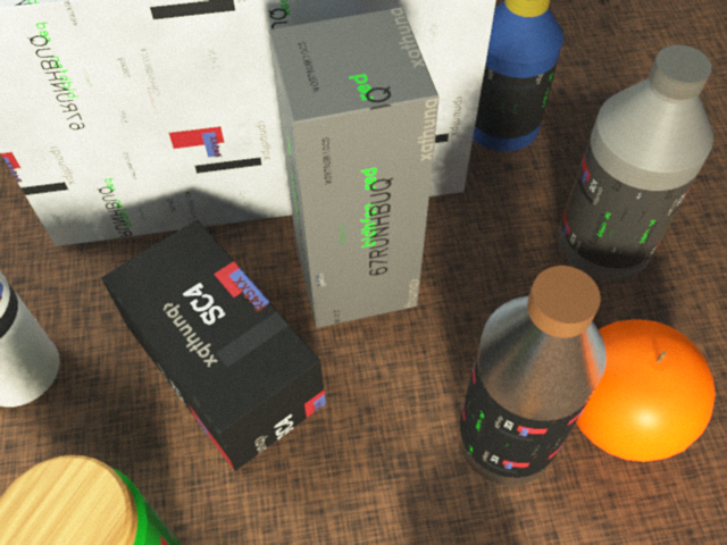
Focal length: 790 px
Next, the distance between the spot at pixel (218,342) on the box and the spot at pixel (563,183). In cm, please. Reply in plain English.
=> Taking depth into account, the spot at pixel (218,342) on the box and the spot at pixel (563,183) are 30.1 cm apart.
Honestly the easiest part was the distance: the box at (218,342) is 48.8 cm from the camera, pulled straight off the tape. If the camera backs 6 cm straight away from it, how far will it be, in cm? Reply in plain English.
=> That comes to 54.8 cm.
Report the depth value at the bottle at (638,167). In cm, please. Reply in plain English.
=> In camera coordinates, the bottle at (638,167) has a depth of 48.8 cm.
